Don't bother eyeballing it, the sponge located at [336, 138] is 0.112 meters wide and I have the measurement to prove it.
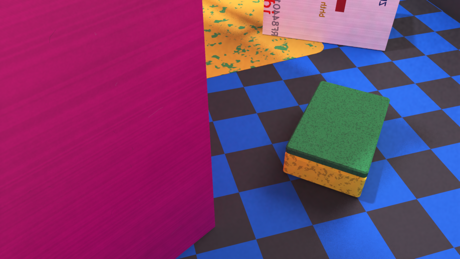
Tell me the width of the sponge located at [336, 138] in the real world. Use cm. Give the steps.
True span = 11.2 cm (given)
So the width is 11.2 cm.
